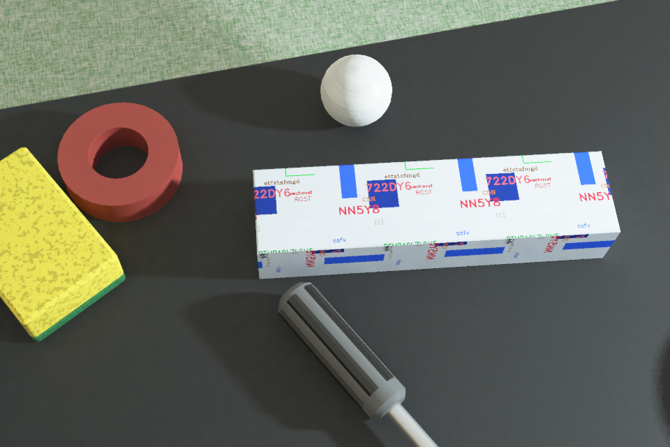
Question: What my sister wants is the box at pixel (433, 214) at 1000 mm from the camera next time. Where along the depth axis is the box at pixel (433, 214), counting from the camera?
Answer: 485 mm

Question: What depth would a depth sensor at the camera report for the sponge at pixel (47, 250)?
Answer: 474 mm

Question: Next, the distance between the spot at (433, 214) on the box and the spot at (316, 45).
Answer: 1266 mm

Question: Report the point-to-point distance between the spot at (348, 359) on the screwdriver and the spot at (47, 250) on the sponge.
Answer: 159 mm

